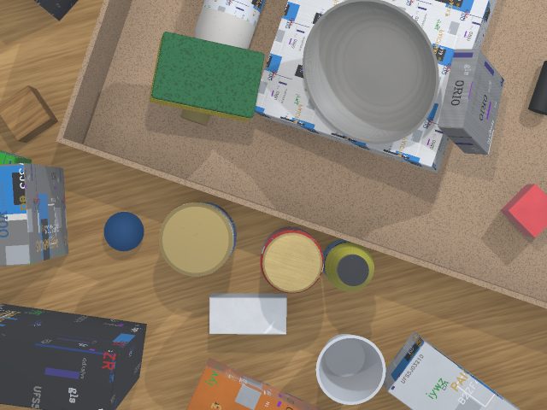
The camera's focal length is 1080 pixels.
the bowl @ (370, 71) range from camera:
107.5 cm
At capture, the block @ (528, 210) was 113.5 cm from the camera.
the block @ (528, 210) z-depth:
113.5 cm
